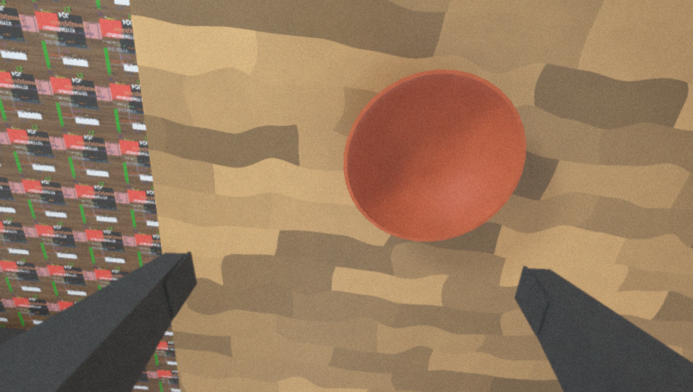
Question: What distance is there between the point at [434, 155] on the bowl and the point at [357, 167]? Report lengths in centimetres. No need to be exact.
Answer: Roughly 8 cm

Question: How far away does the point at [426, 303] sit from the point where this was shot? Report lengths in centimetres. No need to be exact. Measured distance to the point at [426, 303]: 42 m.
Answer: That 42 m doesn't fit this picture. I'd estimate 42 cm.

